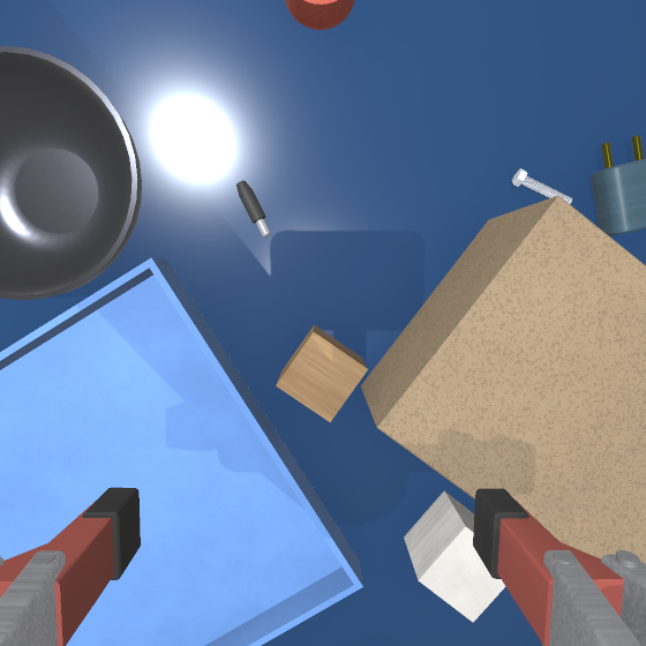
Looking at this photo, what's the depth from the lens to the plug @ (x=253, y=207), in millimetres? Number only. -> 271
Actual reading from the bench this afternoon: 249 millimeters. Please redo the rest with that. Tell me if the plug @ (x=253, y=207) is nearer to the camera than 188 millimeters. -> No.
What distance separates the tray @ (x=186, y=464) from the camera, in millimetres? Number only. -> 270
